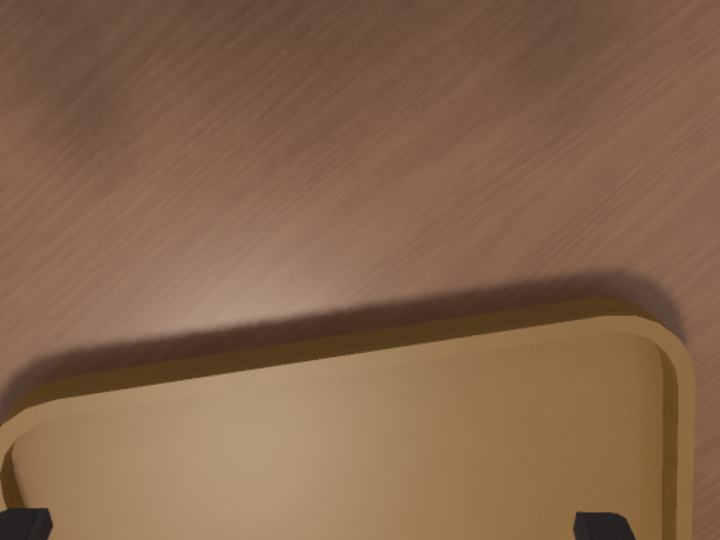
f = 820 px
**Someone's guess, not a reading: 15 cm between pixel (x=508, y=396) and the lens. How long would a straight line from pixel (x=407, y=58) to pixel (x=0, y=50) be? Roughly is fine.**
9 cm

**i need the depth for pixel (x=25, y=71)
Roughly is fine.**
18 cm

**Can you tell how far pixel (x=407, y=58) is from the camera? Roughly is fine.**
18 cm

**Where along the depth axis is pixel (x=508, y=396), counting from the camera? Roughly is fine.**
21 cm

